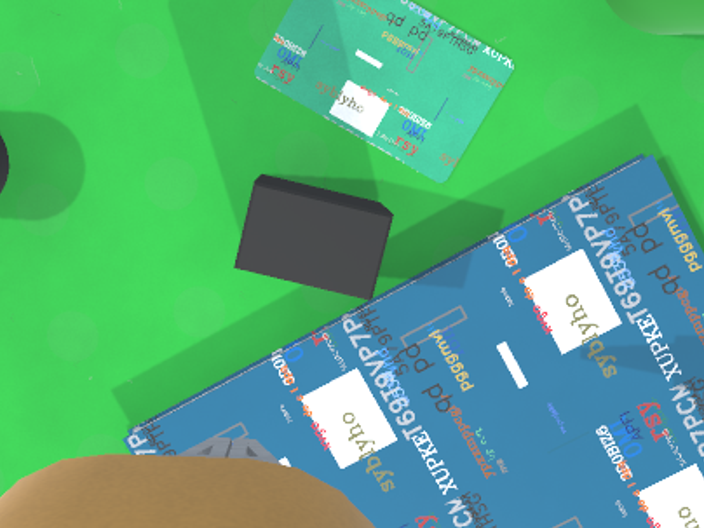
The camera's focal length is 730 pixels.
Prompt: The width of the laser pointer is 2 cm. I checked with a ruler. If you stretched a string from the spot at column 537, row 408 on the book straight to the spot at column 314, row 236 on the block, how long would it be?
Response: I'd say 11.9 cm.

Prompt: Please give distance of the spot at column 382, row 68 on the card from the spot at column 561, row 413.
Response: roughly 15.1 cm

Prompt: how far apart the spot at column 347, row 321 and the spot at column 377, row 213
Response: I'd say 5.8 cm.

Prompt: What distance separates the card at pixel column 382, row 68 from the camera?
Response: 27.7 cm, roughly.

